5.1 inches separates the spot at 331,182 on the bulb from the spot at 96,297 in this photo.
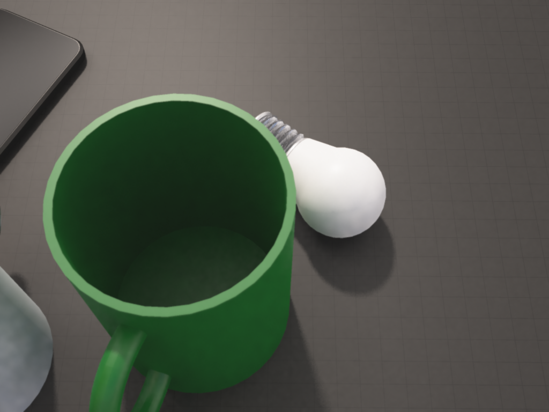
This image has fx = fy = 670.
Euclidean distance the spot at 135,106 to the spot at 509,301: 7.7 inches.
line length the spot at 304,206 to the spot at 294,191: 3.4 inches.
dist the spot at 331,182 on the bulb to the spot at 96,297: 5.1 inches.
